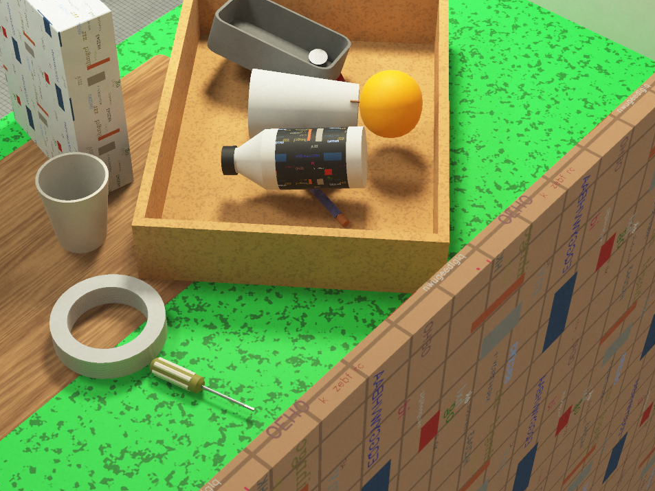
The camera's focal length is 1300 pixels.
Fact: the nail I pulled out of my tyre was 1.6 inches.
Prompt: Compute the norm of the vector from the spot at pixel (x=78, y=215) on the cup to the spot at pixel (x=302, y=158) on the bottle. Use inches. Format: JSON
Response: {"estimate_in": 8.9}

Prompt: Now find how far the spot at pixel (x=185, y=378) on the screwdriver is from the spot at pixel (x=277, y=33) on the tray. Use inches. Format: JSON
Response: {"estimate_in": 19.3}

